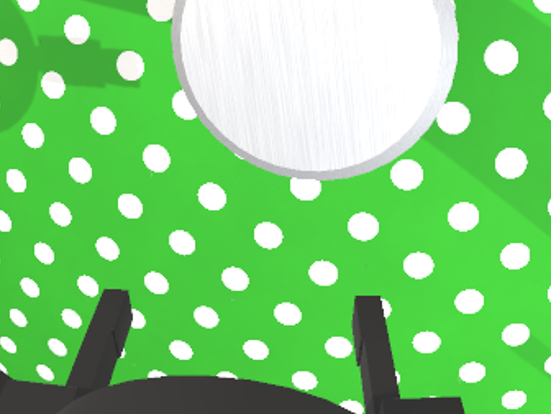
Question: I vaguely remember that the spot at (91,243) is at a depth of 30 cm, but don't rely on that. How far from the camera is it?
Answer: The depth is 31.6 cm.

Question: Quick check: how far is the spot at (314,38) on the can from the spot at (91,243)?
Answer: I get 23.5 cm.

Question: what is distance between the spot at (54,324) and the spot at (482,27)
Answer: Around 30.7 cm, point to point.

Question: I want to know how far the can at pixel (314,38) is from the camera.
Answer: About 11.9 cm.

